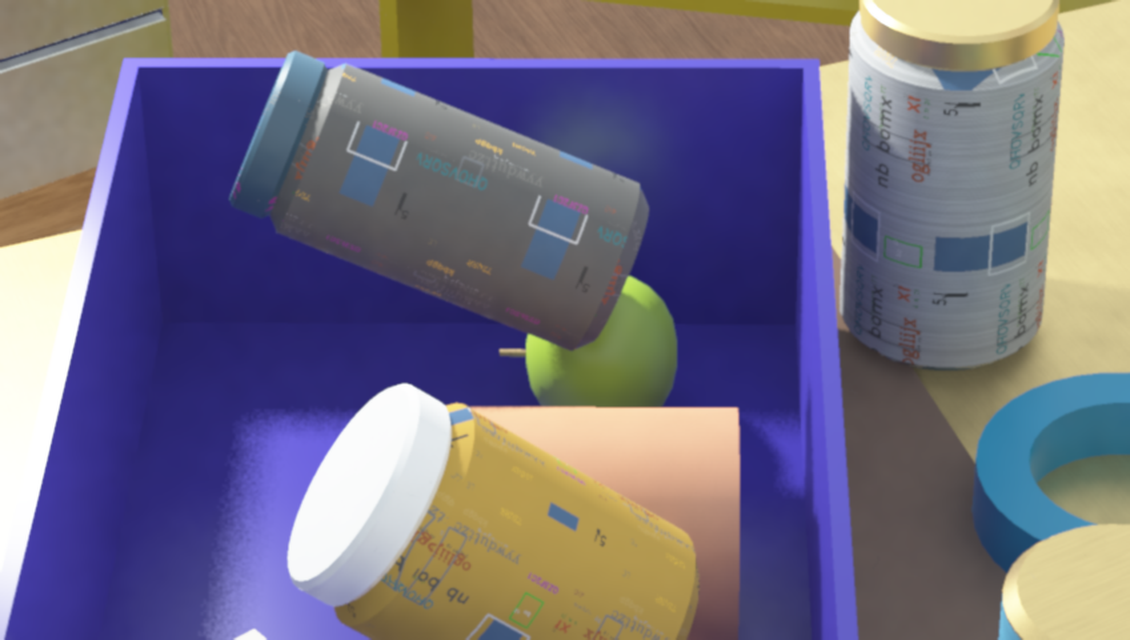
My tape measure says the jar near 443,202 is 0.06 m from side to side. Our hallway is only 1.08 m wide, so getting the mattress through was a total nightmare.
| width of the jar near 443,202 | 0.06 m |
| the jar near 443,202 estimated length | 0.13 m |
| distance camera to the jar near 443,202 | 1.17 m |
